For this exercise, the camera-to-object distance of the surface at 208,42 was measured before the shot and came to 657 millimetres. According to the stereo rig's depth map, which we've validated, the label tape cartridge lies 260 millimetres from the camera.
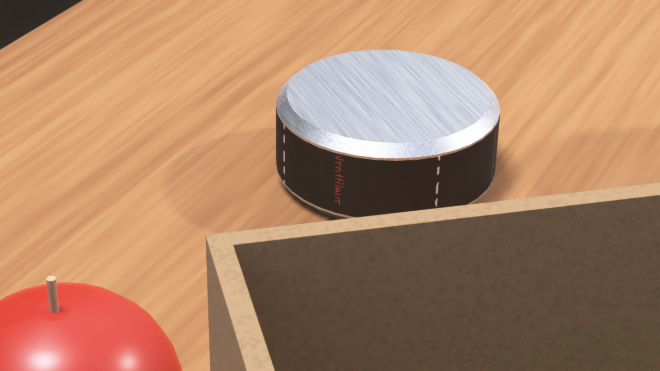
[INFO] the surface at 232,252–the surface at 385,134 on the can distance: 227 millimetres
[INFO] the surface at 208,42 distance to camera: 657 millimetres
